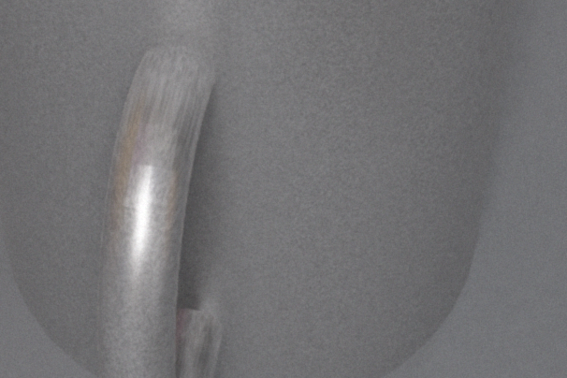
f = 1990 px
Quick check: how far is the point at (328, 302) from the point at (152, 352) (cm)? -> 6 cm.
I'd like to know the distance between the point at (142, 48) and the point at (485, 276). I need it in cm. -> 11 cm.
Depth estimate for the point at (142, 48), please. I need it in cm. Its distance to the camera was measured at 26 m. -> About 26 cm, going by the photo. Is 26 m a typo?
